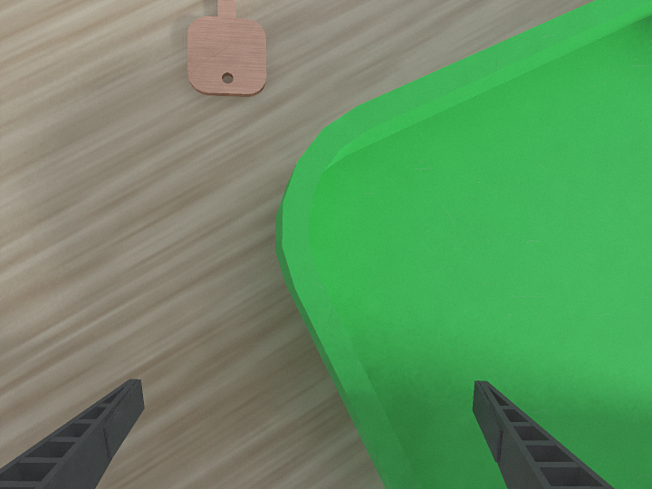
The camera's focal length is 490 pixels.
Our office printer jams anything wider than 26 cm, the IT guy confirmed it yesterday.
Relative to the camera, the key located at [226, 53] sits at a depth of 17 cm.
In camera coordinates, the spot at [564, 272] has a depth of 19 cm.
